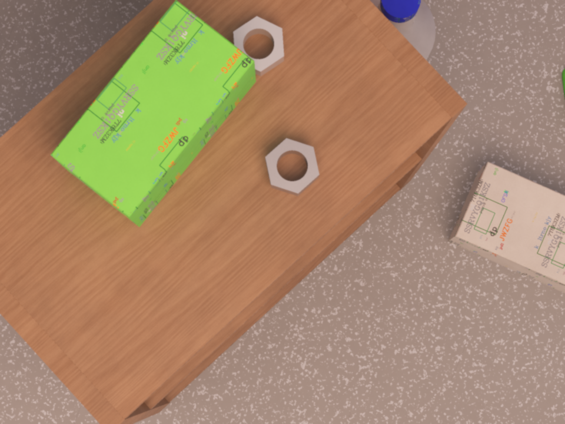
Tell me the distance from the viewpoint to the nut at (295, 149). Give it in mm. 1005 mm
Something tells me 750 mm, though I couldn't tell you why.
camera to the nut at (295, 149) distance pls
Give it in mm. 1005 mm
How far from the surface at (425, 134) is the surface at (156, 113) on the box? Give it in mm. 187 mm
